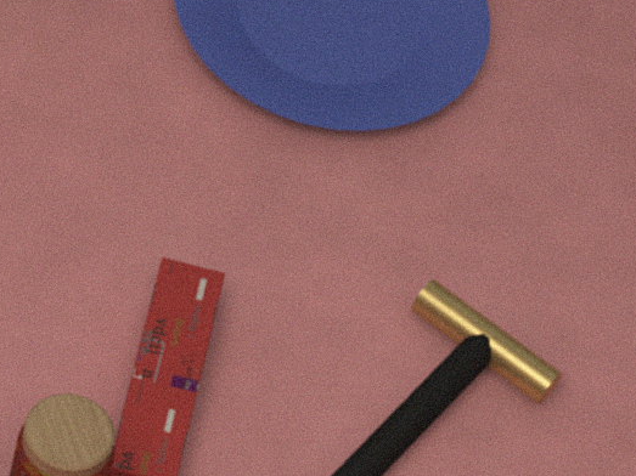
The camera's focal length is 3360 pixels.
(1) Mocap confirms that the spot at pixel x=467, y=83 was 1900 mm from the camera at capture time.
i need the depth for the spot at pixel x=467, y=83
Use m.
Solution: 1.9
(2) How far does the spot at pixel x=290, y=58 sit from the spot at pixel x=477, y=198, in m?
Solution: 0.13
